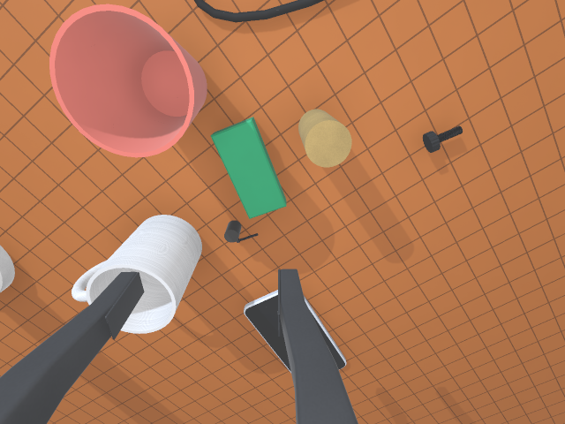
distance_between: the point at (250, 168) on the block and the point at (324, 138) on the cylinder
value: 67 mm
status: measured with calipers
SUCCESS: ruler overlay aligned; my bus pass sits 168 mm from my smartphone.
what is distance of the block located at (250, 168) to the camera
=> 203 mm
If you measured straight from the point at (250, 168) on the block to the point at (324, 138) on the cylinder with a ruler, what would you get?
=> 67 mm
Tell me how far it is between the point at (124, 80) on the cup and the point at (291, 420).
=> 381 mm
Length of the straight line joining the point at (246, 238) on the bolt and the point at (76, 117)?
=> 140 mm
